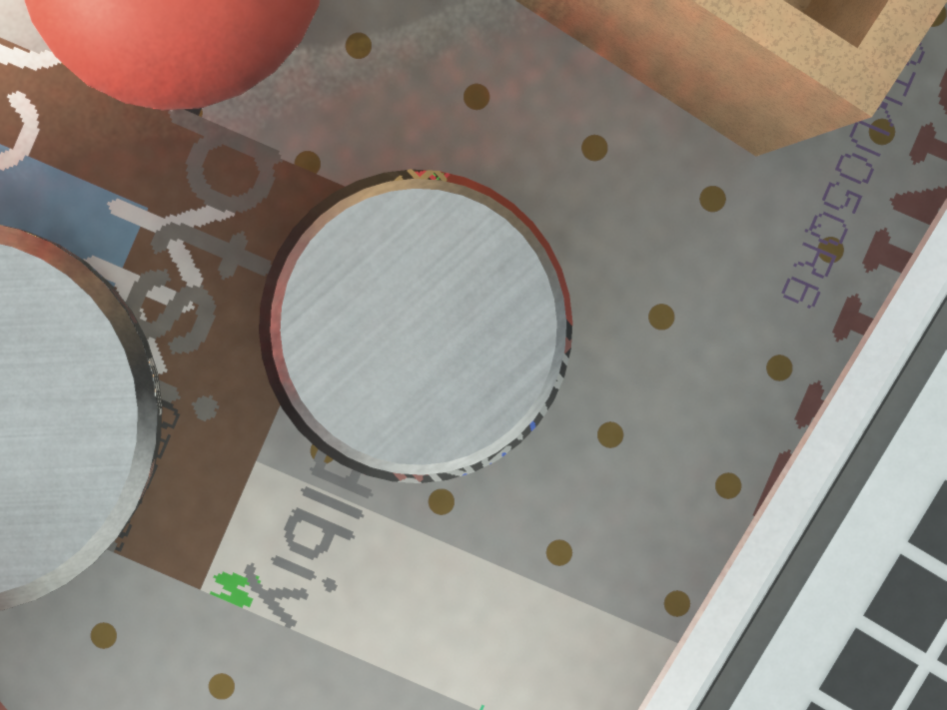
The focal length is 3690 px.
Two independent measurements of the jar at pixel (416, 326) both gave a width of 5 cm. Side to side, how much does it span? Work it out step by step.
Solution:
Physical span ≈ 5.0 cm (your figure)
There's nothing to calculate: the width is 5.0 cm.
